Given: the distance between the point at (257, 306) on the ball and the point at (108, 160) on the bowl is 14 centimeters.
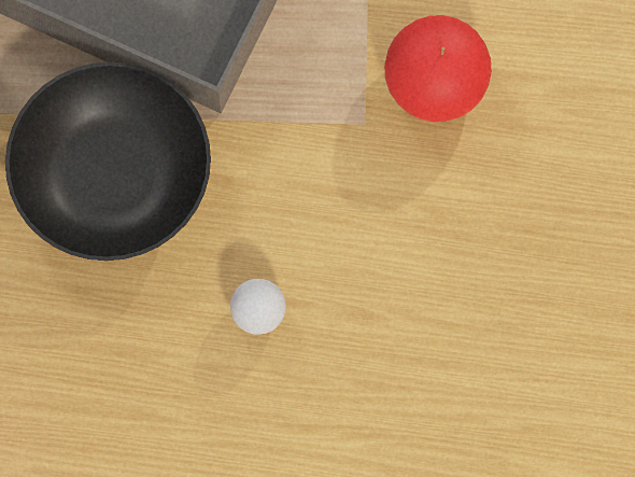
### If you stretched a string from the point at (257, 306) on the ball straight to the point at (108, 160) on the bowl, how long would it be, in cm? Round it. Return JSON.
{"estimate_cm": 14}

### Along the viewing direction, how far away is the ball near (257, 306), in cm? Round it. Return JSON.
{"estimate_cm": 111}

